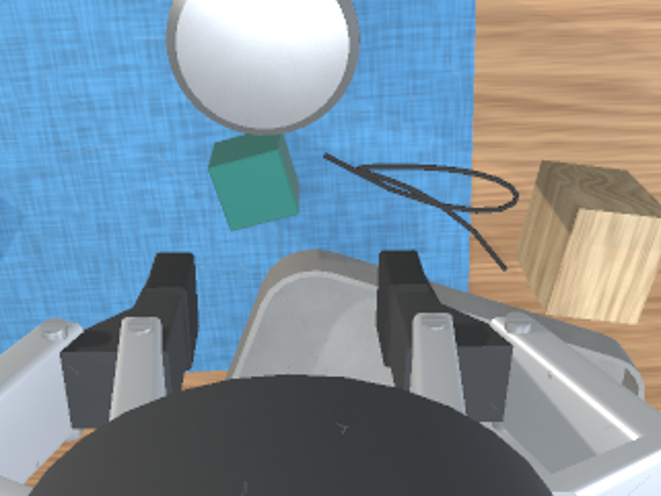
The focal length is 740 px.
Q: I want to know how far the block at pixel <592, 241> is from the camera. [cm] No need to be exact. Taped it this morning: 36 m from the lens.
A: Roughly 36 cm. The 36 m figure must have the wrong number or unit.
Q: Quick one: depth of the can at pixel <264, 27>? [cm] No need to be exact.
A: 24 cm.
